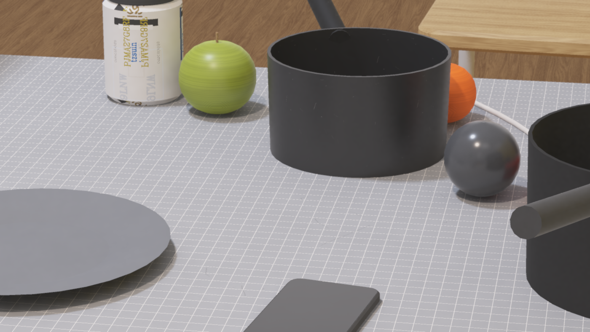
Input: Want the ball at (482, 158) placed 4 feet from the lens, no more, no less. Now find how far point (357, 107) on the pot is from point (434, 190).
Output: 0.3 feet
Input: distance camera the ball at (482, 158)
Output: 5.2 feet
